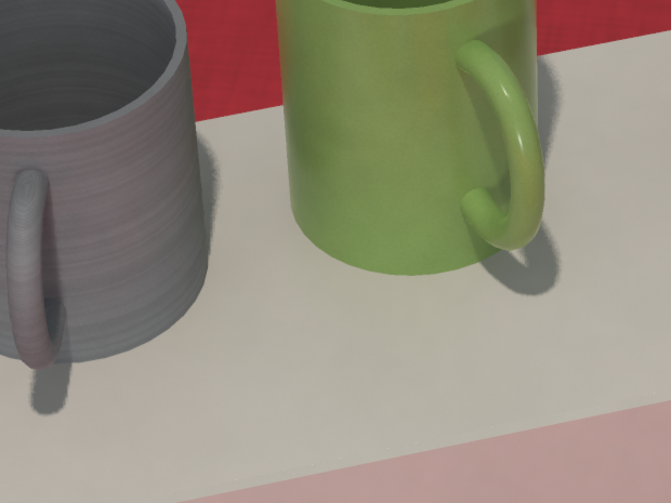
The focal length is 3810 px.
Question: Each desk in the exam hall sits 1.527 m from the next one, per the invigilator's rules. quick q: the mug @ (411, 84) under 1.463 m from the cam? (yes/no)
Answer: Yes.

